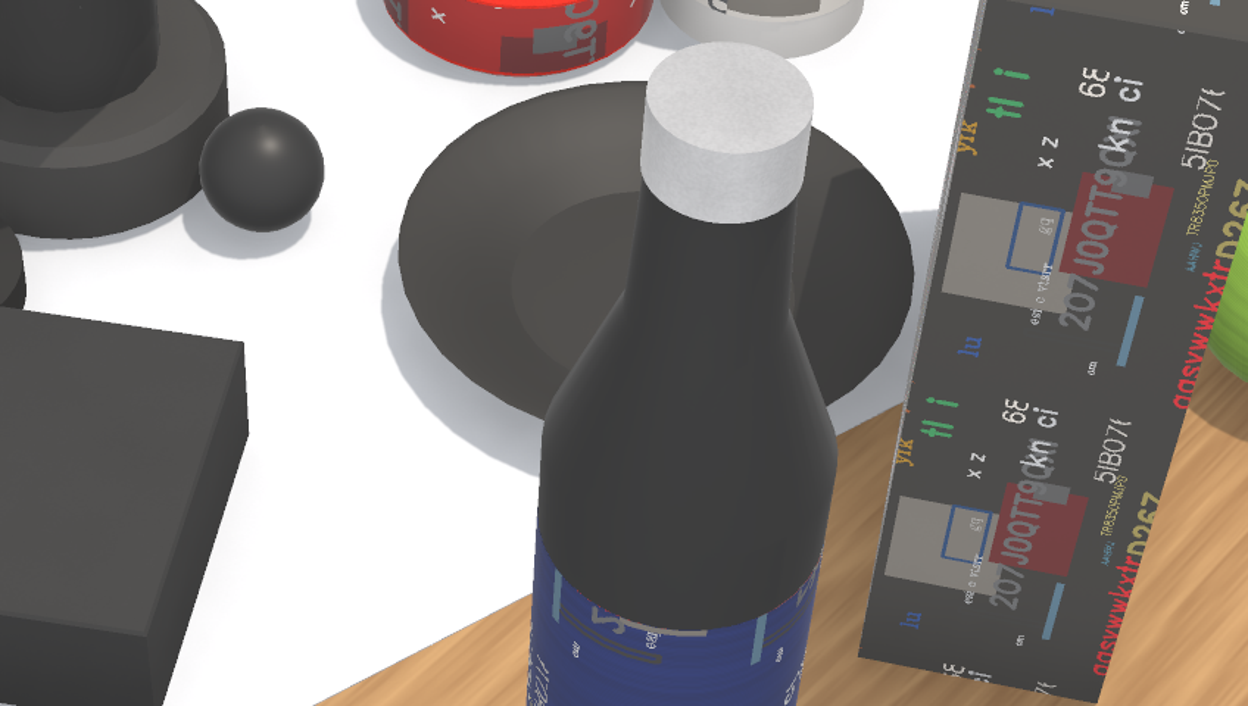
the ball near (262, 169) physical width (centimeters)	3
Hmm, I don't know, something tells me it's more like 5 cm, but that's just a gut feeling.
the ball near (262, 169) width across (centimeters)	3
